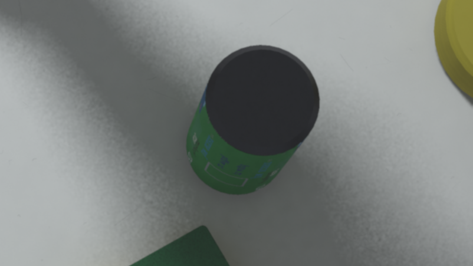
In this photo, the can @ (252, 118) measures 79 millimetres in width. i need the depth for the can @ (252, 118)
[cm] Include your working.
Physical span = 7.9 cm, as given
Endpoints: (201, 99), (302, 142)
Span in pixels = sqrt((302 - 201)**2 + (142 - 99)**2) = 110 px
Focal length ~ 1310 px
Distance from the camera = focal length * physical span / span in pixels = 1310 * 7.9 / 110 = 94.1 cm
